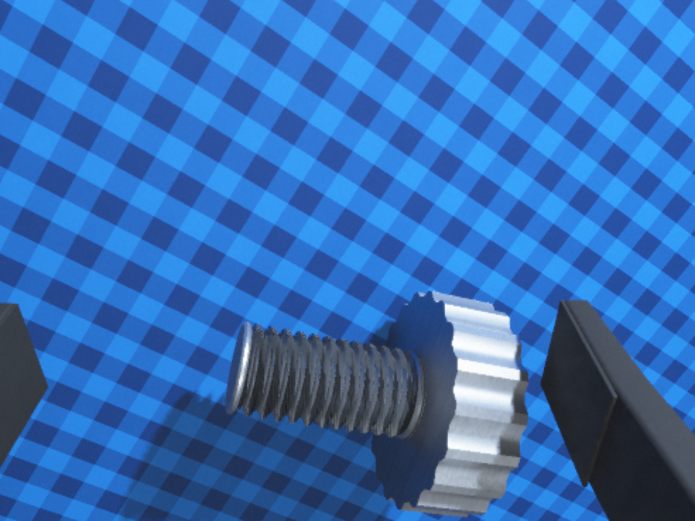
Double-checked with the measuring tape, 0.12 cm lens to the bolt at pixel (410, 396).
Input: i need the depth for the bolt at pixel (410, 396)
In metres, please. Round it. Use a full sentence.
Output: About 0.12 m, going by the photo. Is 0.12 cm a typo?
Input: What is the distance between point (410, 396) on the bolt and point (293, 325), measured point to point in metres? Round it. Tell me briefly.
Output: ~0.04 m
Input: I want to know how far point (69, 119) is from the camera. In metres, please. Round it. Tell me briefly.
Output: It's 0.12 m away.
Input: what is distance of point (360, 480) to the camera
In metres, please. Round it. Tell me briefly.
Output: About 0.17 m.
